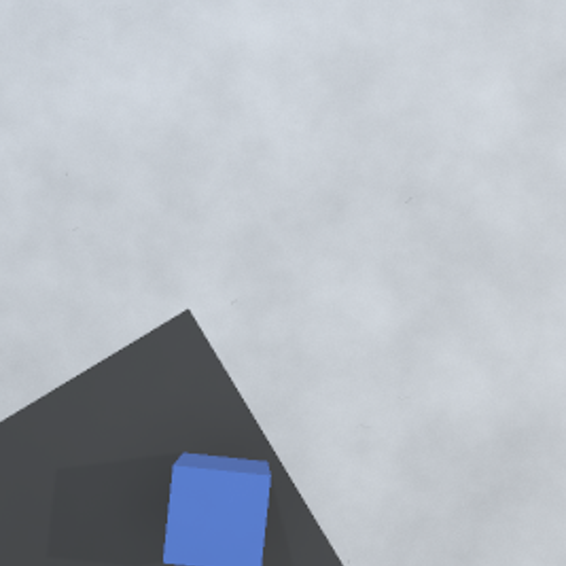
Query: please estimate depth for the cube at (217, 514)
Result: About 24.3 cm.
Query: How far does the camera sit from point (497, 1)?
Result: About 33.1 cm.
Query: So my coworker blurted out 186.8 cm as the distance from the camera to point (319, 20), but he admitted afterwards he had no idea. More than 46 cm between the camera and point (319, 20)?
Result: No.
